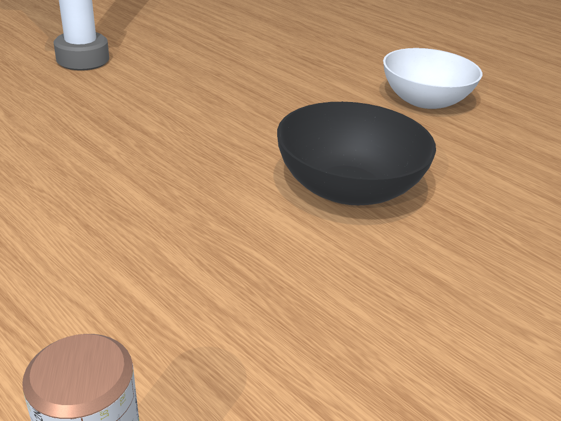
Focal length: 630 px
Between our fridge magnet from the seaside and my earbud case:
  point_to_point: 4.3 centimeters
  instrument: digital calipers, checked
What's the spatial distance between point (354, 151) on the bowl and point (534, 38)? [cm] 61.2
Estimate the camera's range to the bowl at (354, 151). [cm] 74.9
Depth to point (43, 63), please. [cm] 93
